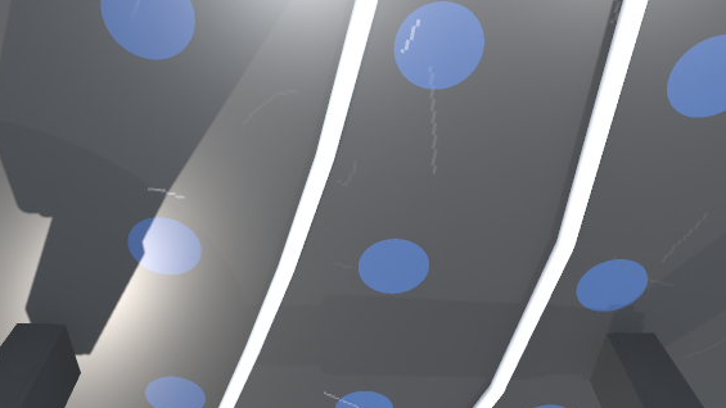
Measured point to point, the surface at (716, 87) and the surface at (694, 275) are 38 millimetres apart.
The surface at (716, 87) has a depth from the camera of 94 millimetres.
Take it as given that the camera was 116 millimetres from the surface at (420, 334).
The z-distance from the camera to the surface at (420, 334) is 116 millimetres.
